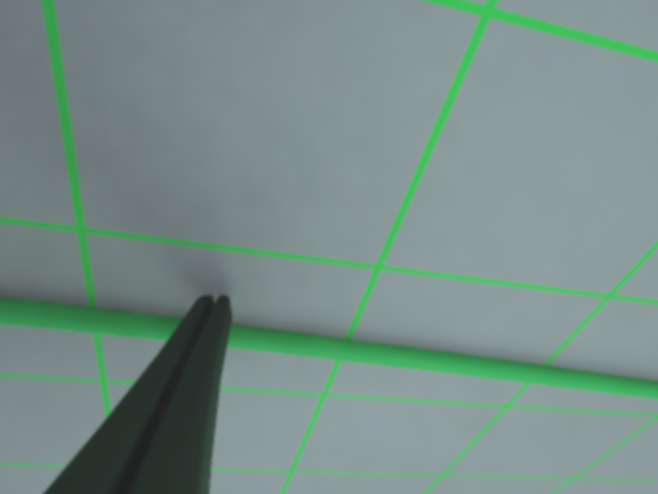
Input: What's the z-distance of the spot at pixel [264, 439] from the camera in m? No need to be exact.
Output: About 0.16m
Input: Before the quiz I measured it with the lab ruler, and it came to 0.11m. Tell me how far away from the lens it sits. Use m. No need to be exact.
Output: 0.11m
